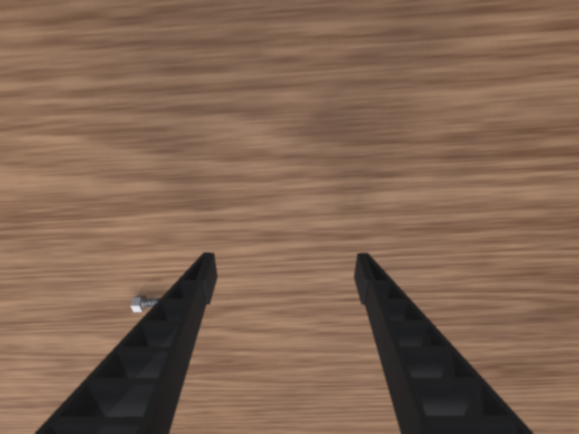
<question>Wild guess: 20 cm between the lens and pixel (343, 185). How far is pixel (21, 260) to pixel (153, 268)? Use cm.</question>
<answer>8.1 centimetres.</answer>
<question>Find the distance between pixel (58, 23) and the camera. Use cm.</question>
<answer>12.4 centimetres.</answer>
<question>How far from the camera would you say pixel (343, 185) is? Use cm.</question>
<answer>15.9 centimetres.</answer>
